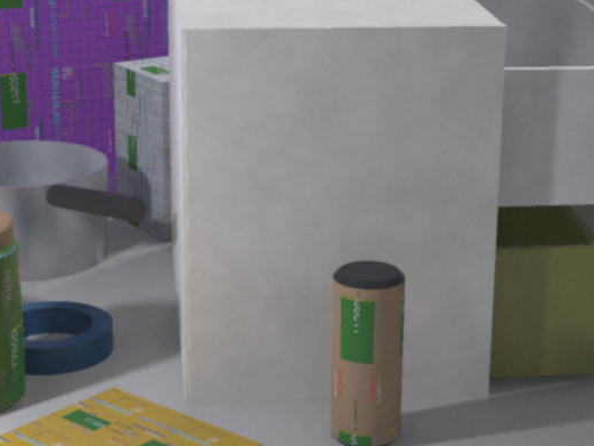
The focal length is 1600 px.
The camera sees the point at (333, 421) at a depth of 119.6 cm.
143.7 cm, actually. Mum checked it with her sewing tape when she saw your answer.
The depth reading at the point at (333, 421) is 143.7 cm.
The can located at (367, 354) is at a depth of 139.5 cm.
